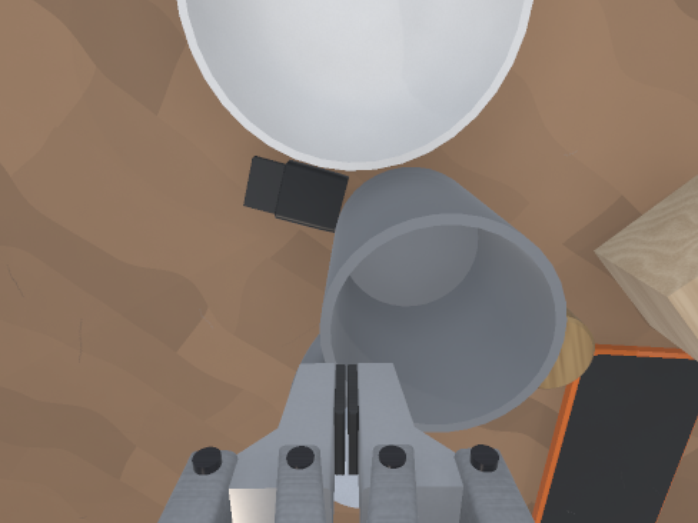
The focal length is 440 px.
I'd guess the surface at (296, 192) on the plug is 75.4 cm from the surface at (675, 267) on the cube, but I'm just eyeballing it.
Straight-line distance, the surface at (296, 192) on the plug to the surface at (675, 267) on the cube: 14.9 cm.
